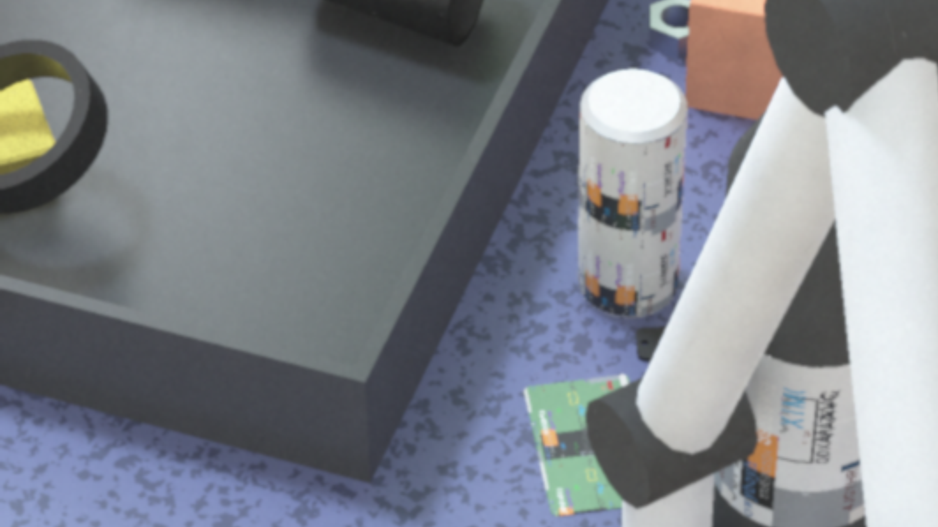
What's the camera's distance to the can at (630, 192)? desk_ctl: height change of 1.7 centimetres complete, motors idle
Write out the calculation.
True size ≈ 5.2 cm
Edges: (579, 192), (681, 194)
Size in pixels = sqrt((681 - 579)^2 + (194 - 192)^2) = 102 px
Focal length ≈ 3070 px
Distance = focal length * true size / size in pixels = 3070 * 5.2 / 102 = 156.5 cm
